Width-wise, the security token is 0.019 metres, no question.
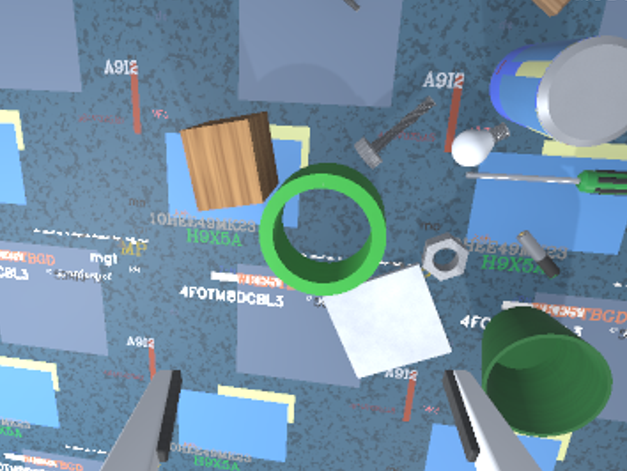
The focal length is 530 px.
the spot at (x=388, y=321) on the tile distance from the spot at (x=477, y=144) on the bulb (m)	0.166
